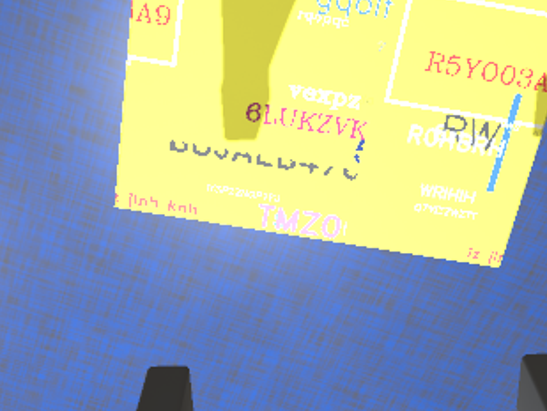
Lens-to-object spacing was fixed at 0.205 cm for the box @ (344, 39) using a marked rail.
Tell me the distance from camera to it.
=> It looks closer to 0.205 meters, so I'd double-check that 0.205 cm.
